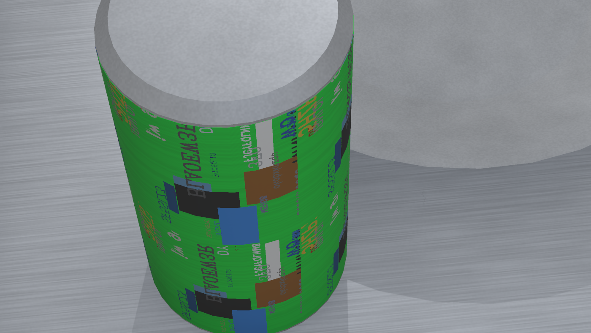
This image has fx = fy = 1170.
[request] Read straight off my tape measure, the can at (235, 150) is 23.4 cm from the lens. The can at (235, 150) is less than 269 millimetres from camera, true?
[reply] yes
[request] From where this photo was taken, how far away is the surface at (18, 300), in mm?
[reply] 314 millimetres
